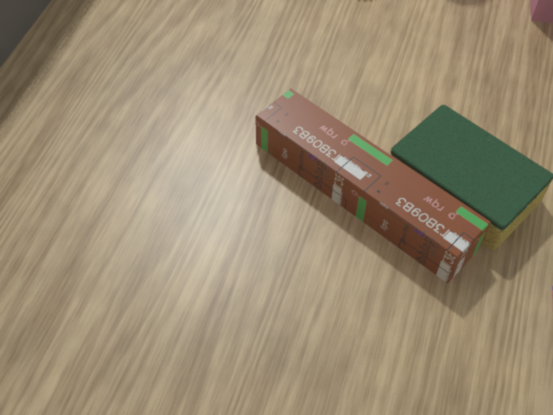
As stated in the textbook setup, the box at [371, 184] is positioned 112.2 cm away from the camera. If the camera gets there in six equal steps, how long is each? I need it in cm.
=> 18.7
